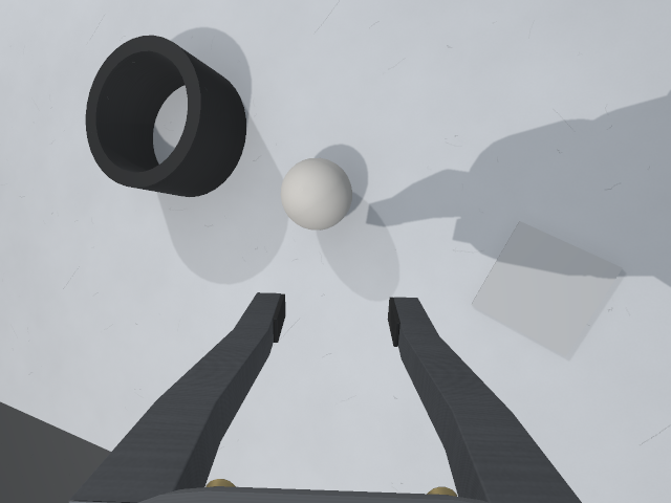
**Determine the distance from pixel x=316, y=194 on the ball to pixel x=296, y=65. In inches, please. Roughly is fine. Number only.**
4

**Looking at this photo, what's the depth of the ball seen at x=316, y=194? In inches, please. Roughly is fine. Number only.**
8

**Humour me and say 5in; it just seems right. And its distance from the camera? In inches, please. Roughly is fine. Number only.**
8

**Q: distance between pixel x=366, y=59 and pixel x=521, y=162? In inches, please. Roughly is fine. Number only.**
4

